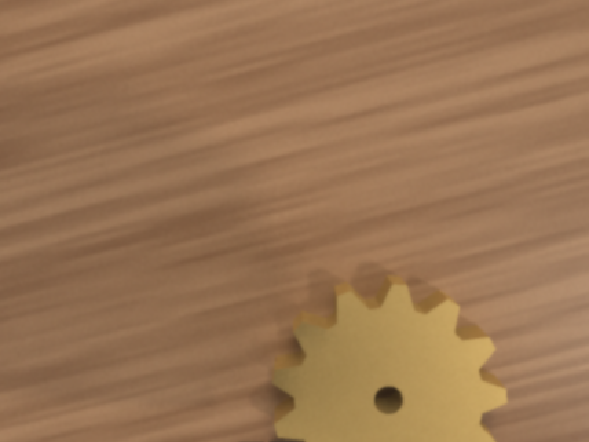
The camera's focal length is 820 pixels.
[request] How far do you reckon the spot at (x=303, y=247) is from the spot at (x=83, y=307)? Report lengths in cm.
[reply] 4.7
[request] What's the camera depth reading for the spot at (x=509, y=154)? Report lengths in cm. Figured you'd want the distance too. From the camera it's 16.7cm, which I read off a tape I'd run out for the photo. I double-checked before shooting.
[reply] 16.7
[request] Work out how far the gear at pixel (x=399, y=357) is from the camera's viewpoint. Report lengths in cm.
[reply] 16.2
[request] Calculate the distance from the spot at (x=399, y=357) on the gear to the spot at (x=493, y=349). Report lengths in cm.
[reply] 1.8
